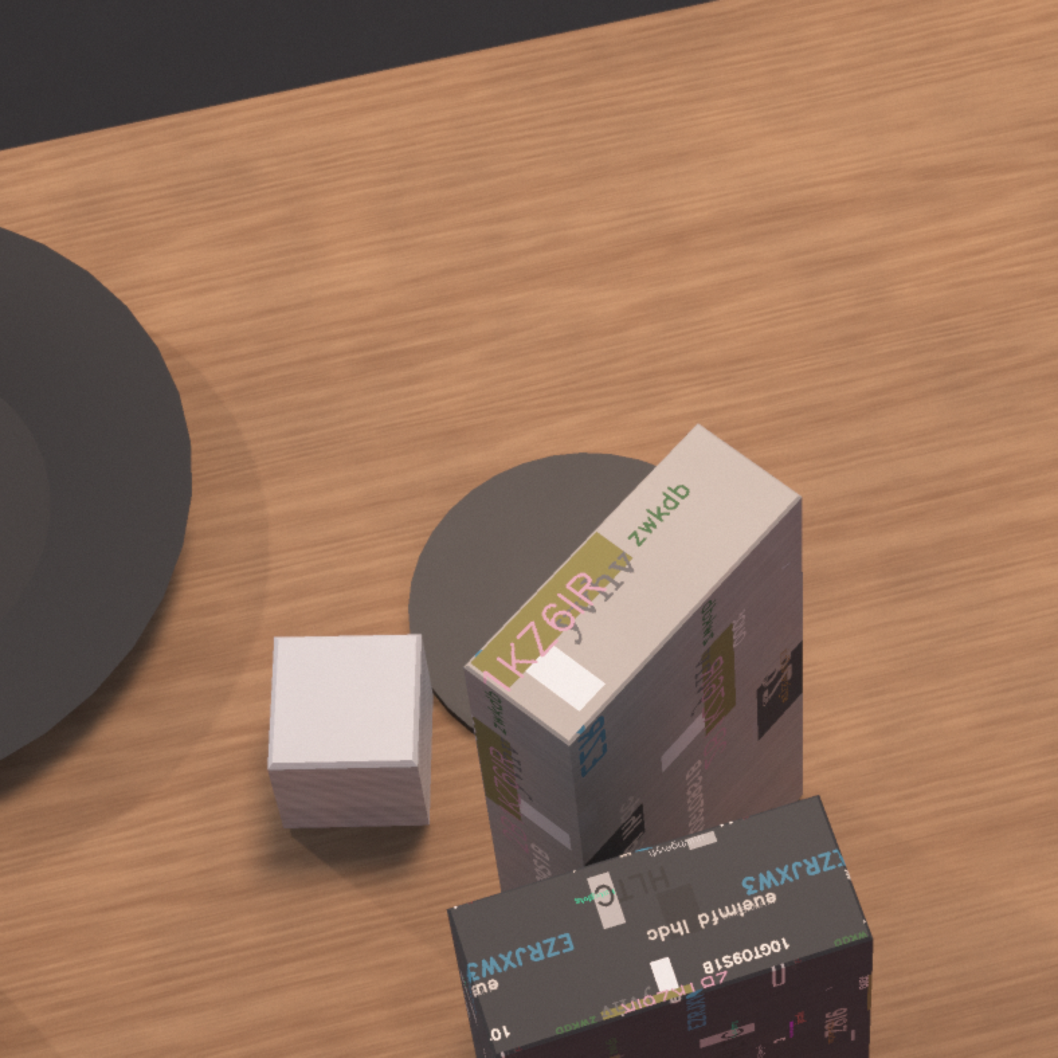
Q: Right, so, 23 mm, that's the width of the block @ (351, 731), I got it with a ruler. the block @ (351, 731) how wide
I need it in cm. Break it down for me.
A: Actual size = 2.3 cm (as stated)
So the width is 2.3 cm.
